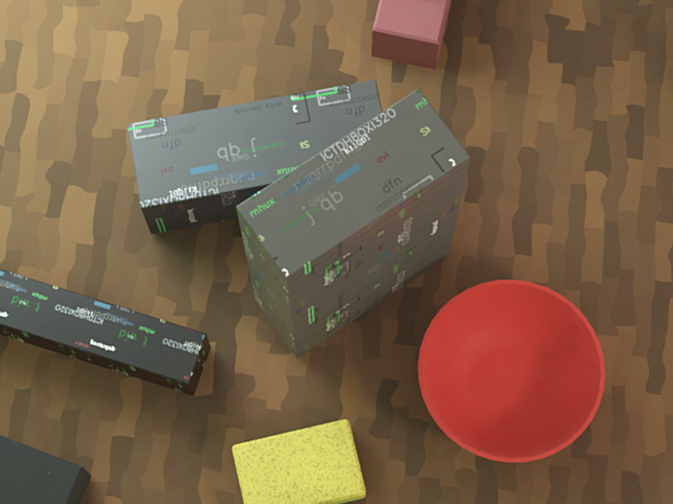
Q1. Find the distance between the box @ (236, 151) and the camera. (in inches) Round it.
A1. 47 in

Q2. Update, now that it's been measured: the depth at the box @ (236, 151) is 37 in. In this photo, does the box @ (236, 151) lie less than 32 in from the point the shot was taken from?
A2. nope

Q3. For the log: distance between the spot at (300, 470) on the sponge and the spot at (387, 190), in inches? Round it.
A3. 8 in

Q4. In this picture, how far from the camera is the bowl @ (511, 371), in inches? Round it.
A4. 37 in

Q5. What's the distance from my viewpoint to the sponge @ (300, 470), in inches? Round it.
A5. 36 in

